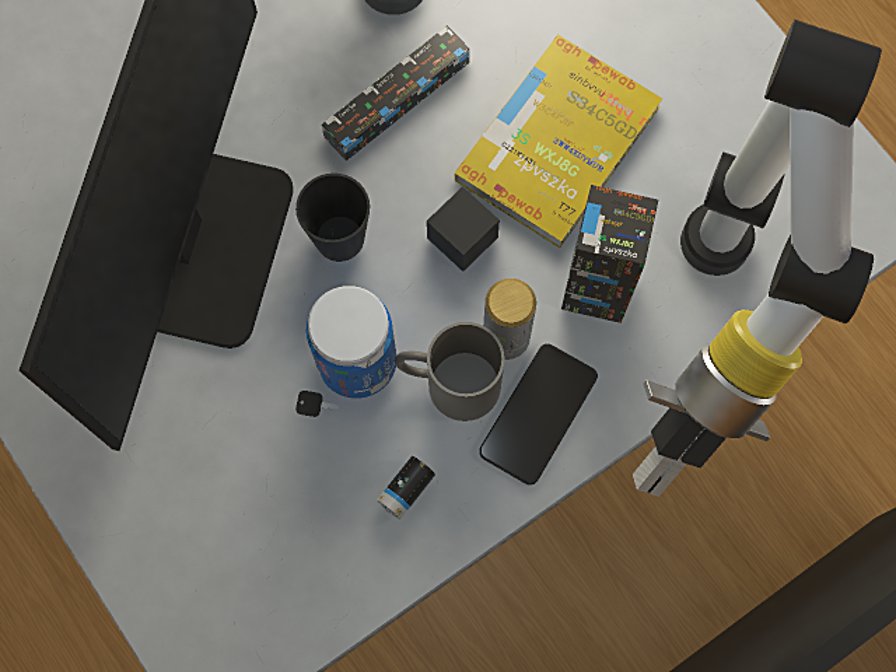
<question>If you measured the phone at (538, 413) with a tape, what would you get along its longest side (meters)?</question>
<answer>0.15</answer>
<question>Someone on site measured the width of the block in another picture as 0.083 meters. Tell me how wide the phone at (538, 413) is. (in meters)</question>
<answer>0.07</answer>
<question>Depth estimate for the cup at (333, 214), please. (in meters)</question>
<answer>1.58</answer>
